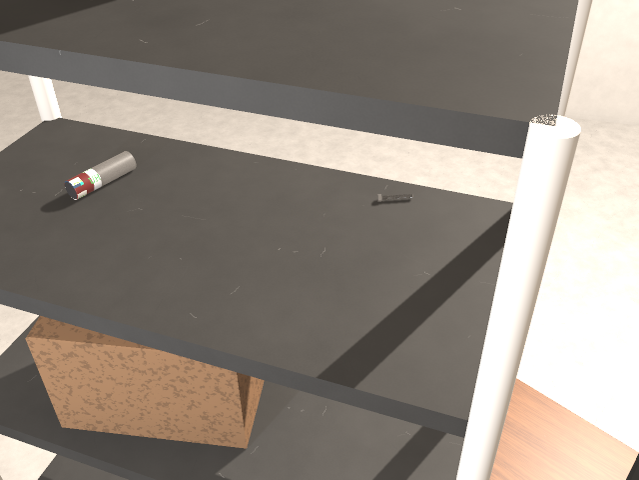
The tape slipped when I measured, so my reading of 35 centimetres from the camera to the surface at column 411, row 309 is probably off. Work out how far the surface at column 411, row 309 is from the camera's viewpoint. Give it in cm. Approximately 37 cm.
